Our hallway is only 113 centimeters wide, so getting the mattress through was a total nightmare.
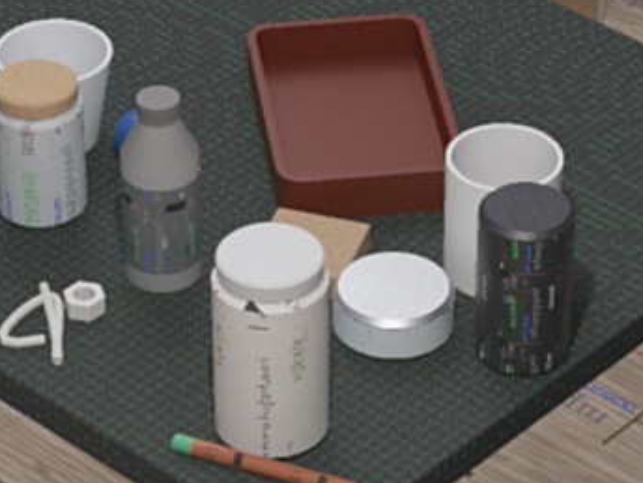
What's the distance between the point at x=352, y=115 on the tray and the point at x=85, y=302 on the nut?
31 centimeters
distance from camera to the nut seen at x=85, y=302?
241 centimeters
